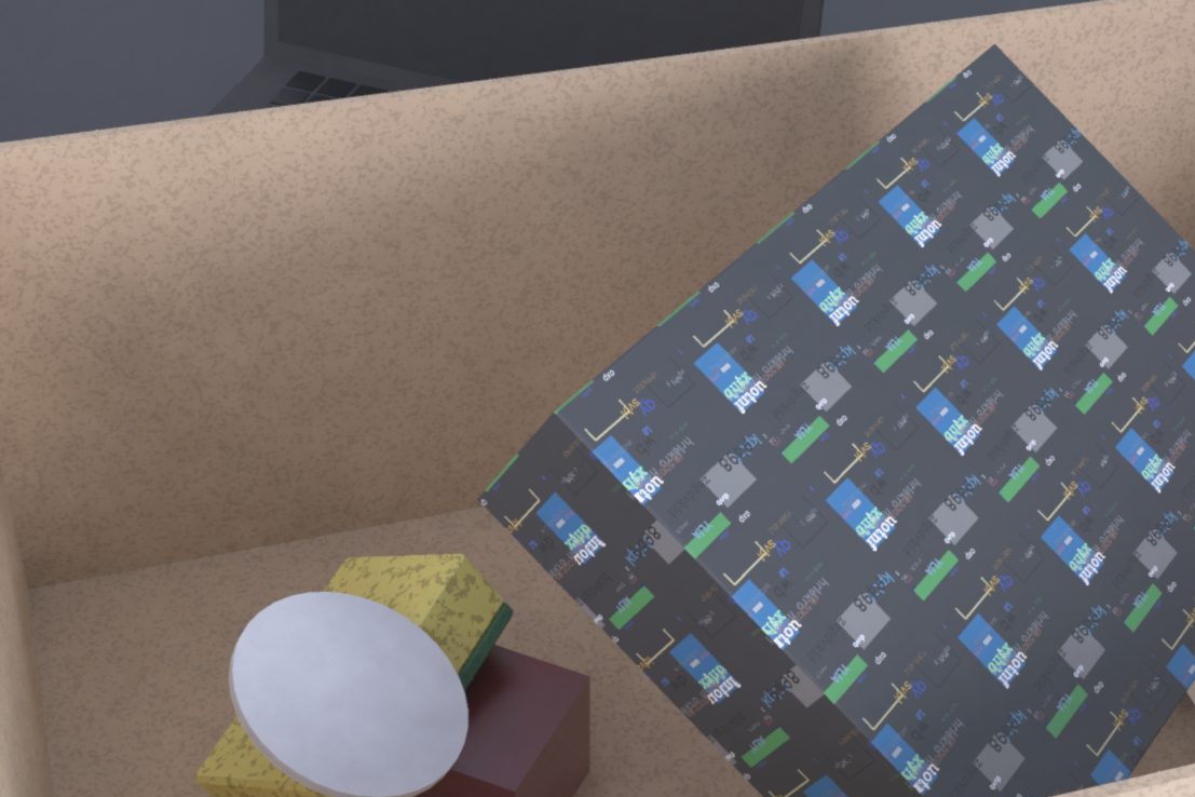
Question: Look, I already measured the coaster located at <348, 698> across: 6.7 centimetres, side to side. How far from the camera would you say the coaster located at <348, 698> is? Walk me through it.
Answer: True span ≈ 6.7 cm, as given
Edge pixels: (238, 642), (459, 753)
Span in pixels = sqrt((459 - 238)^2 + (753 - 642)^2) = 247 px
Focal length ≈ 2270 px
Depth = focal length * true span / span in pixels = 2270 * 6.7 / 247 = 61.6 cm
